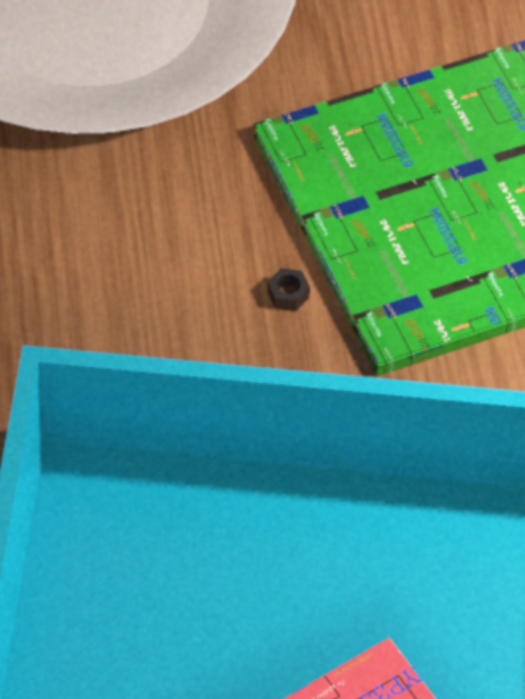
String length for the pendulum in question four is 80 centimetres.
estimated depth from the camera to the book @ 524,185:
142.7 centimetres
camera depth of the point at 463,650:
128.1 centimetres
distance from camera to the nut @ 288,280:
139.7 centimetres
